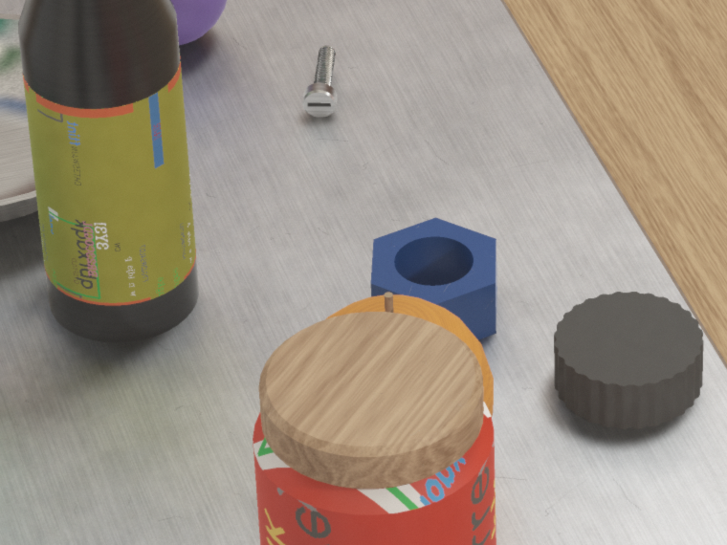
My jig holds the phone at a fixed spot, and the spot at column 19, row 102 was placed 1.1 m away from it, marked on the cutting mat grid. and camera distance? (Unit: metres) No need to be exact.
1.1 m
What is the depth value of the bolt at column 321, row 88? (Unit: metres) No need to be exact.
1.09 m
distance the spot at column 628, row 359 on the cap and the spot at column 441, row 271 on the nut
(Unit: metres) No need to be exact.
0.07 m
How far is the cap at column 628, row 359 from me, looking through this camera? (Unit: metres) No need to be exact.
0.98 m
